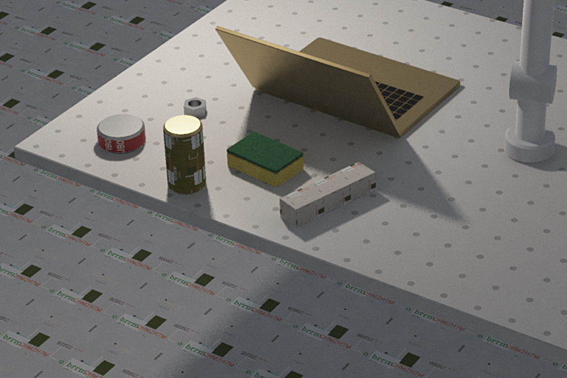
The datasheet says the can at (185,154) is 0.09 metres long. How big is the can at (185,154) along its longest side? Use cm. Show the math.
Real size = 9.0 cm (your figure)
No estimate is needed, so the answer is 9.0 cm.
